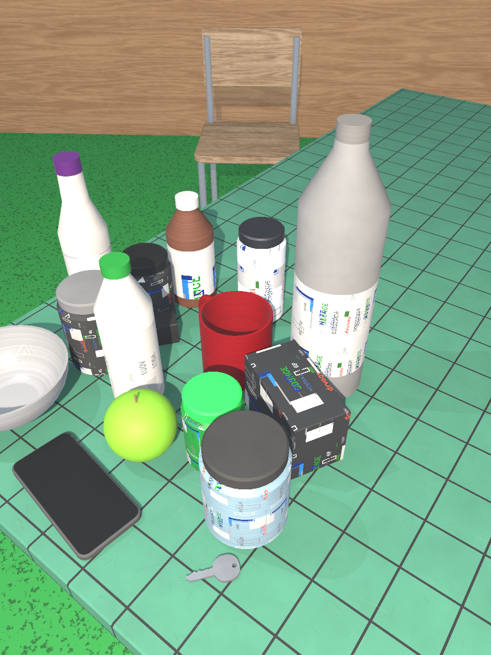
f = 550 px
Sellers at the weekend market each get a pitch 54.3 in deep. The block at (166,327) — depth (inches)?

27.5

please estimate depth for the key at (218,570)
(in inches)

19.1

